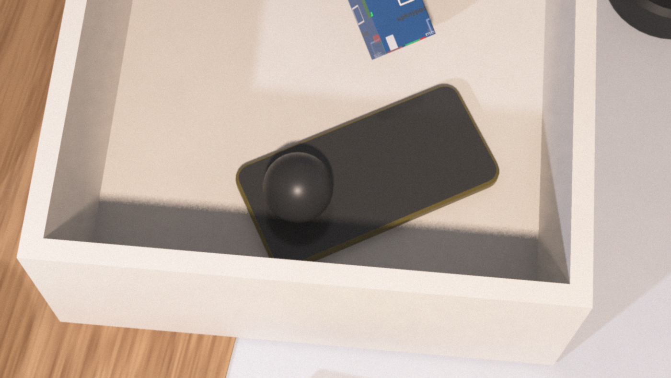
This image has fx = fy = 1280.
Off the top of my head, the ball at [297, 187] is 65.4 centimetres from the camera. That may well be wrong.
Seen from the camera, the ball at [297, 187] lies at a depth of 75.6 centimetres.
